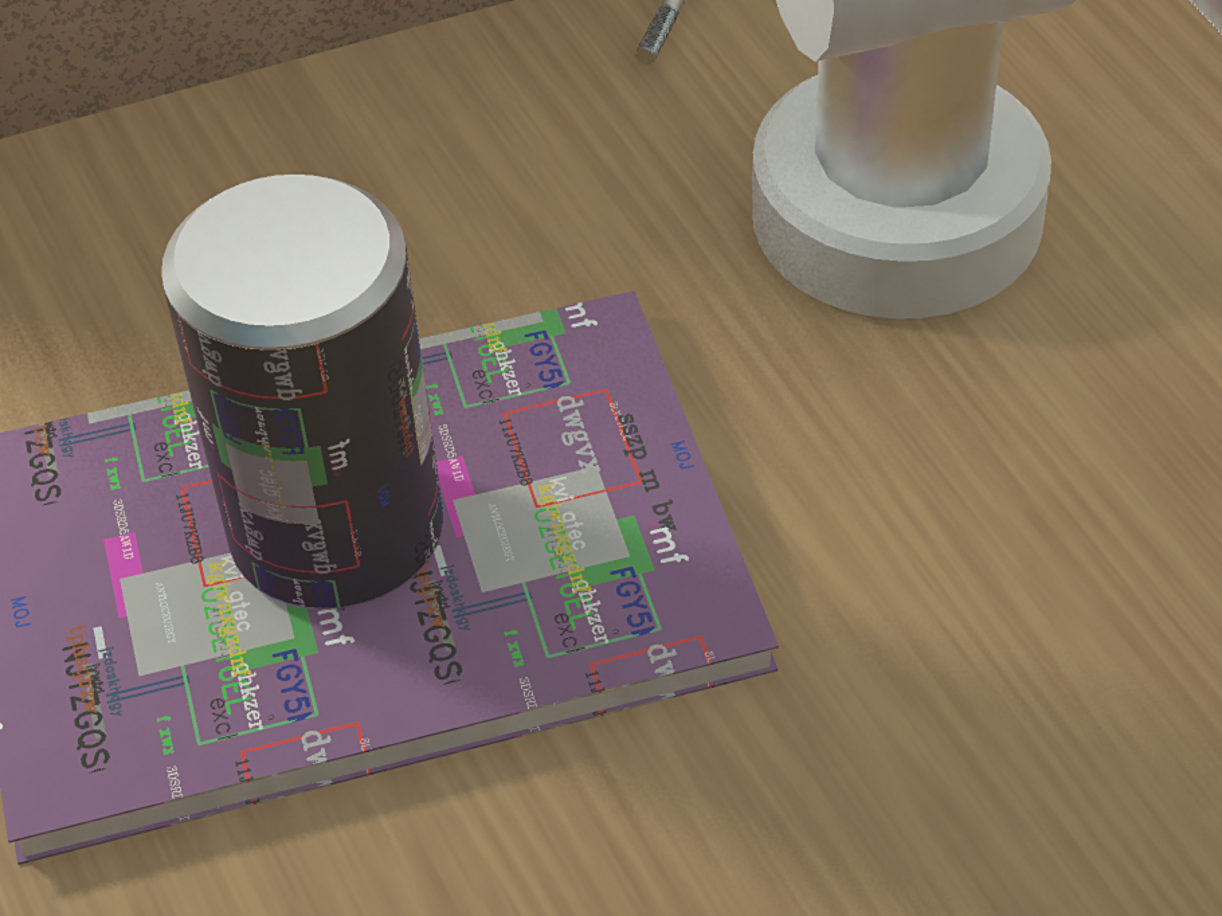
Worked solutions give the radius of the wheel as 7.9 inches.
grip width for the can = 2.5 inches
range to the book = 28.4 inches
